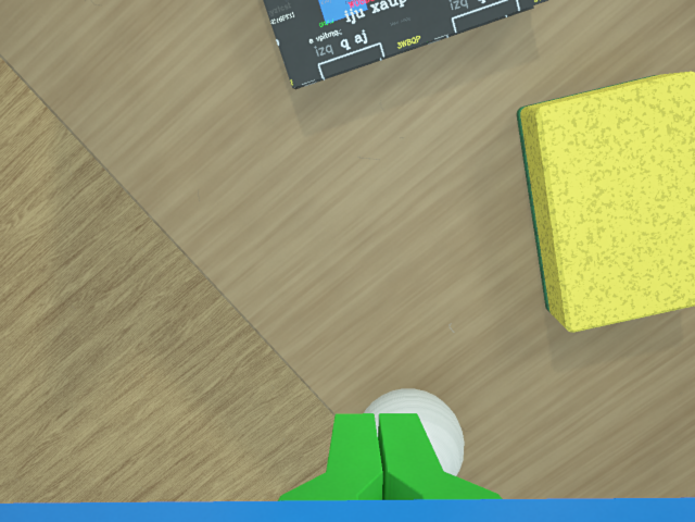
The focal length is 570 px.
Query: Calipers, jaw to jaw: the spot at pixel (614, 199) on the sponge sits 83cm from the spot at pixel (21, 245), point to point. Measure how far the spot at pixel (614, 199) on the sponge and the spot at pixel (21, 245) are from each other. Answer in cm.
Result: 83cm
